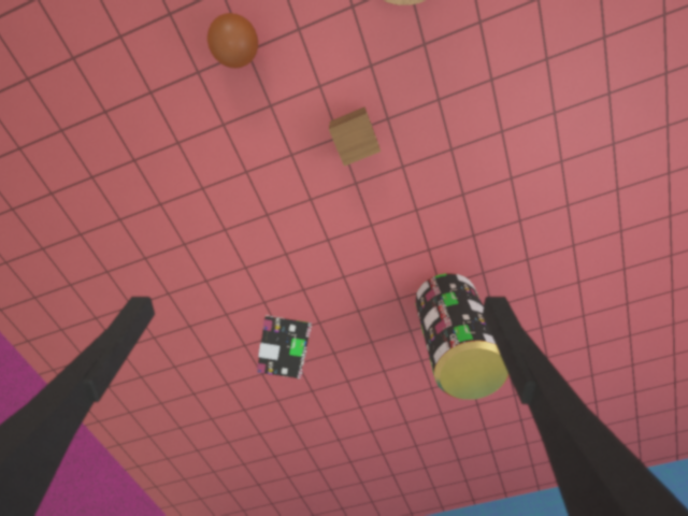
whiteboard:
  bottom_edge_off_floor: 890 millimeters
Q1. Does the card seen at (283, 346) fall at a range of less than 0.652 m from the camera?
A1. yes

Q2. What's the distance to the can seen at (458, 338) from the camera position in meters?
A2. About 0.382 m.

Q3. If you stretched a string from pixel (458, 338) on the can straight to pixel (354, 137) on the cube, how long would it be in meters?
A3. About 0.192 m, straight-line.

